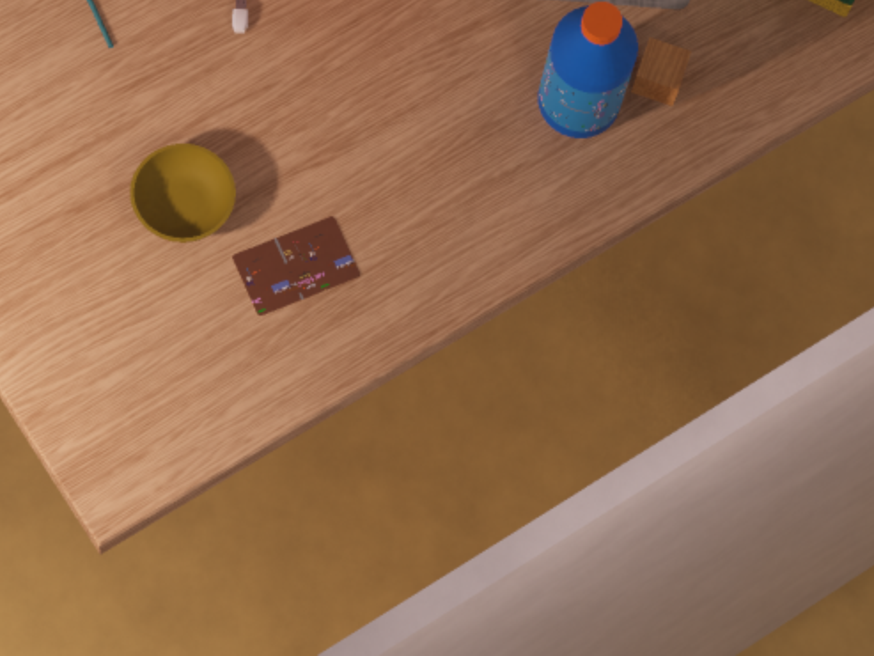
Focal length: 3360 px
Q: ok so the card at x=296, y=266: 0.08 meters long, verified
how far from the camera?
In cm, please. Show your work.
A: True span ≈ 8.0 cm (from the question)
Opposite edges: (245, 285), (345, 246)
Apparent span = √((345 - 245)² + (285 - 246)²) = 107 px
Distance from the camera = focal length · true span / apparent span = 3360 · 8.0 / 107 = 251.2 cm
